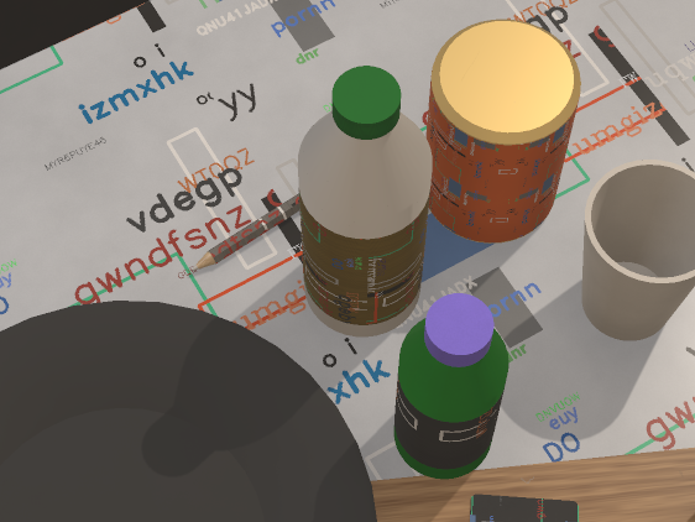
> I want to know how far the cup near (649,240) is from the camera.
~82cm.
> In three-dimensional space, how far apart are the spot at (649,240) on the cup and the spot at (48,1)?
~44.3cm.
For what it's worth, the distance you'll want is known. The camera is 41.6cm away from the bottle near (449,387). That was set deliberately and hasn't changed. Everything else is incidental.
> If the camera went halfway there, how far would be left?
20.8cm.
